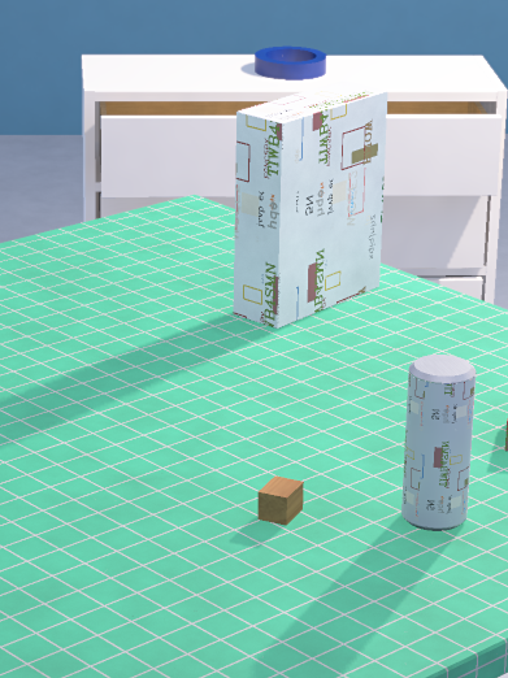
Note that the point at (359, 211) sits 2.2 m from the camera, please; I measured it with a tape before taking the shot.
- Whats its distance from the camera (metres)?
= 2.2
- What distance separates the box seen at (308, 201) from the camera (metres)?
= 2.13
